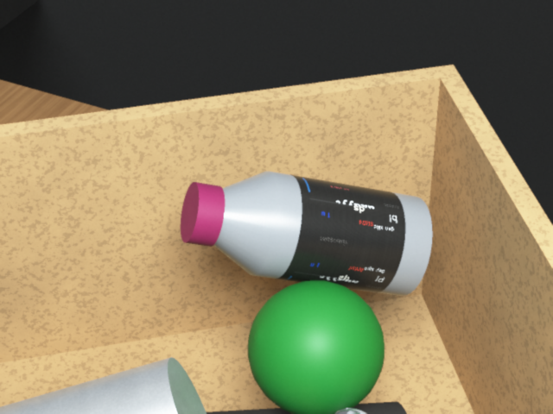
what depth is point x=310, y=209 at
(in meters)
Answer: 0.526 metres
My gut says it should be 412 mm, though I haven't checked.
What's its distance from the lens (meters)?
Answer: 0.526 metres
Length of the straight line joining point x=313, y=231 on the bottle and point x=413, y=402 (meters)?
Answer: 0.17 metres
